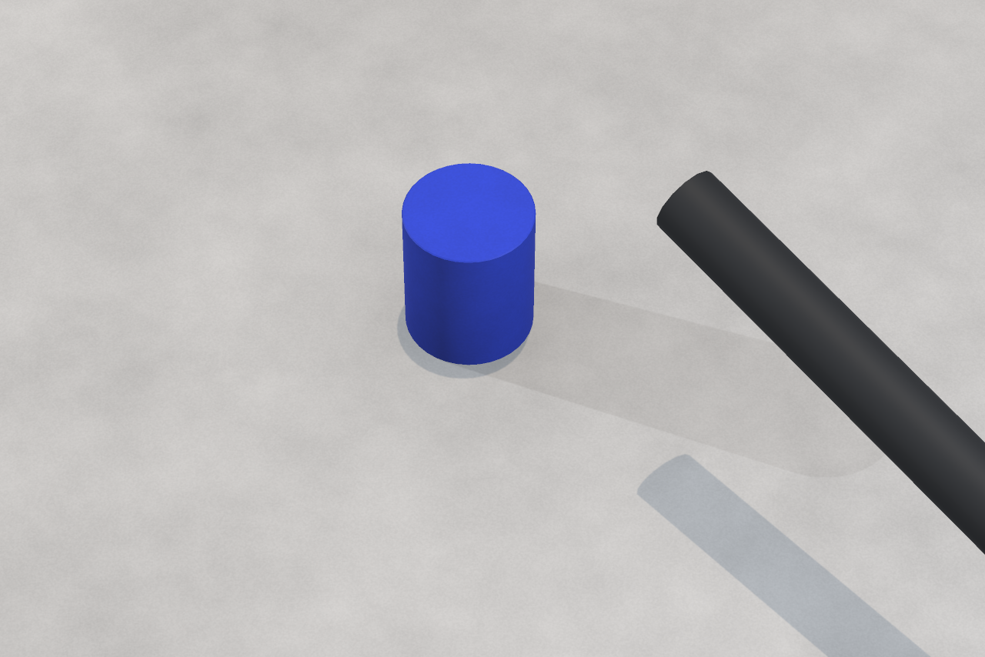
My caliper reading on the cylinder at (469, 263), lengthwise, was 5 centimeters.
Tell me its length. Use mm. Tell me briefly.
50 mm end to end.
